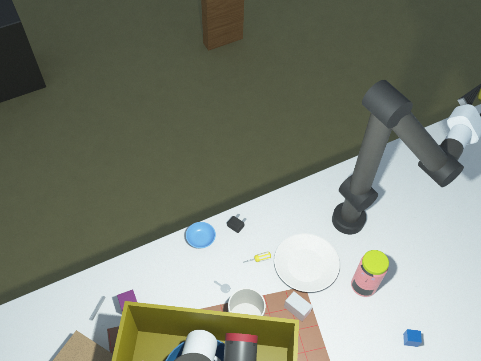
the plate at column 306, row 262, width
About 0.17 metres.
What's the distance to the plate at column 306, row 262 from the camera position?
About 1.43 metres.
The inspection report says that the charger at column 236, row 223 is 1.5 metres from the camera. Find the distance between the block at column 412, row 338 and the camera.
About 1.31 metres.
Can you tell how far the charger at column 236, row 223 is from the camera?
1.5 metres.
